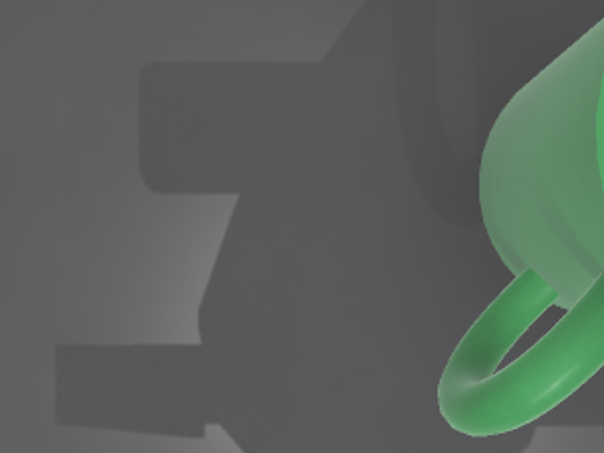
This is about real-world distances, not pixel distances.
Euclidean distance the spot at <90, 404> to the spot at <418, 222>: 0.097m
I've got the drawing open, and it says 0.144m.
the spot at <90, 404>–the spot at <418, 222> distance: 0.144m
